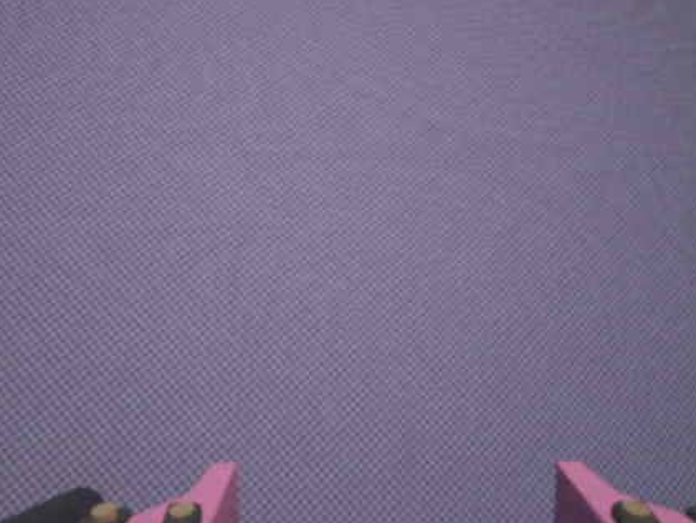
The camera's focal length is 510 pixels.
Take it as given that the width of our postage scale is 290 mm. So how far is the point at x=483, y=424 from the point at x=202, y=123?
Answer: 826 mm.
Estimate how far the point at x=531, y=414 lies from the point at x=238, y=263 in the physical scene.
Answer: 646 mm.
